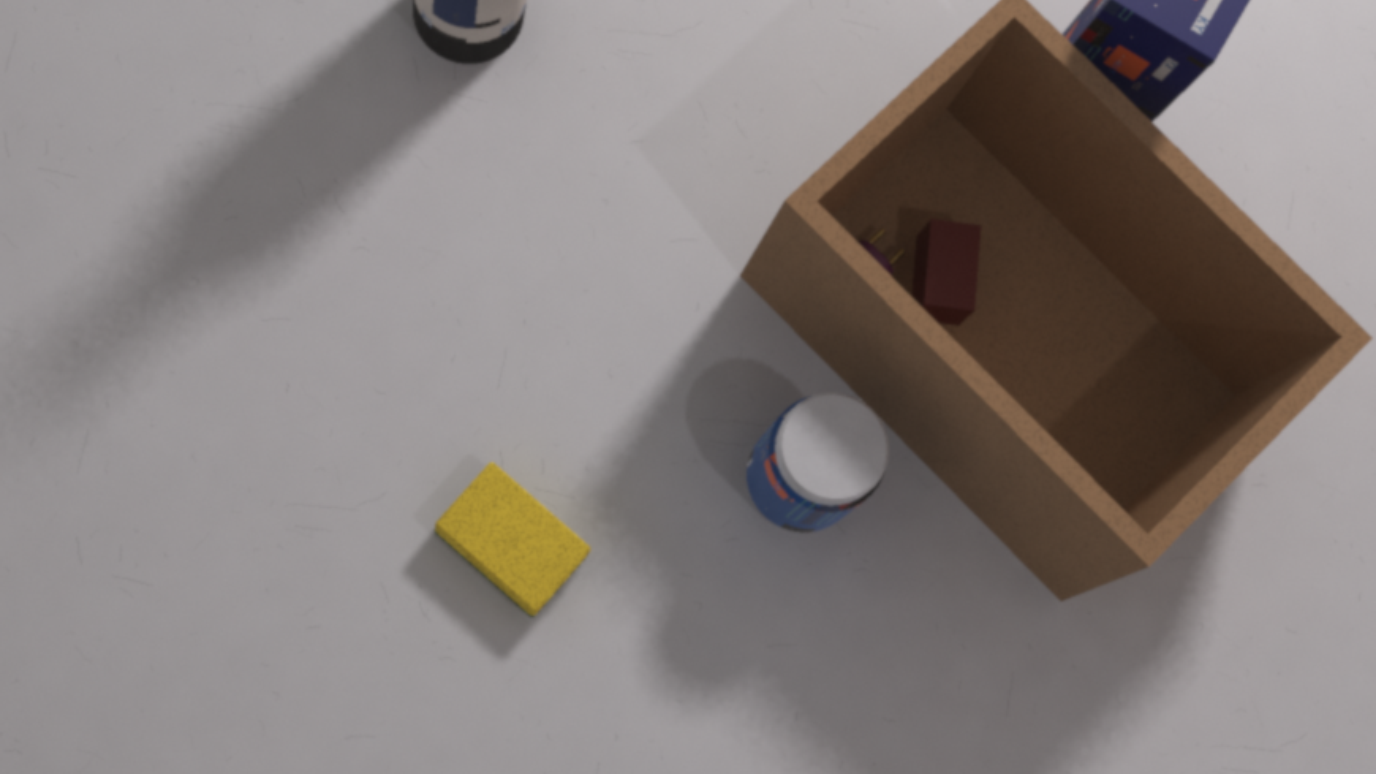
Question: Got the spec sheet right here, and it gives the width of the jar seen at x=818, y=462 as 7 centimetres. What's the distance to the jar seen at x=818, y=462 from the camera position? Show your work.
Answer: Physical span ≈ 7.0 cm (as stated)
Endpoints: (776, 421), (859, 504)
Apparent span = √((859 − 776)² + (504 − 421)²) = 117 px
Focal length ≈ 2190 px
Distance from the camera = focal length × physical span / apparent span = 2190 × 7.0 / 117 = 131.0 cm
